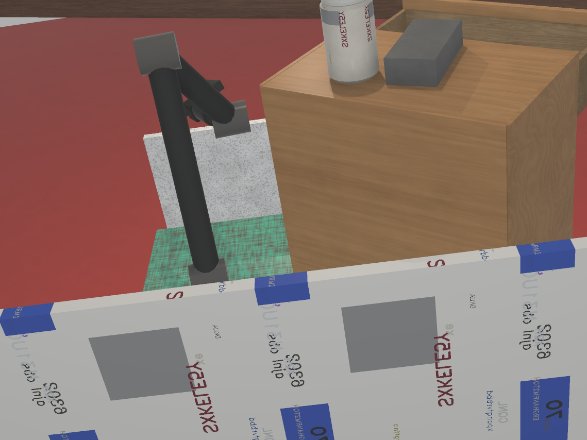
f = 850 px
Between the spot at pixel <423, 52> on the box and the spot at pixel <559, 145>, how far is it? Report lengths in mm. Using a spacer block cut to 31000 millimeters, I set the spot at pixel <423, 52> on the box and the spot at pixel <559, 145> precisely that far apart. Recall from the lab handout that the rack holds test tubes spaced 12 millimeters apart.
31000 millimeters can't be right. It looks like about 255 millimeters.
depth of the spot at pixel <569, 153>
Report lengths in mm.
1331 millimeters
